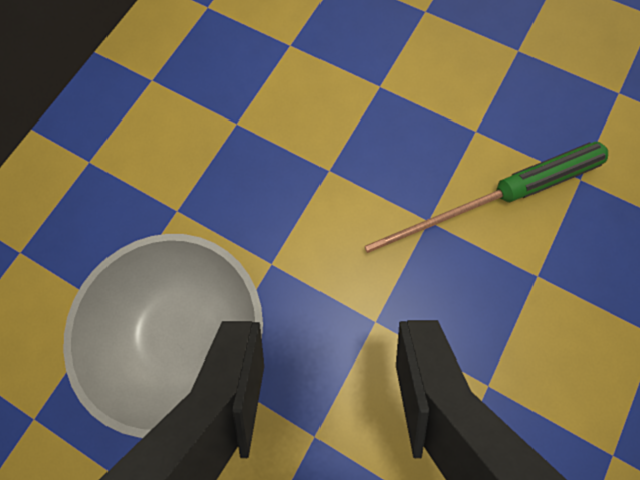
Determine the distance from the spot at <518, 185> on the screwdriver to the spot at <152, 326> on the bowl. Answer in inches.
7.2 inches
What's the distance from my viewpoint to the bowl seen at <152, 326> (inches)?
7.8 inches
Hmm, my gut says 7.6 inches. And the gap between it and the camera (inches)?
7.8 inches
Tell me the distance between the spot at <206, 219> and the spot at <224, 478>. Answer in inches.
4.6 inches
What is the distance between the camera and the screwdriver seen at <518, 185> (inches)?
8 inches
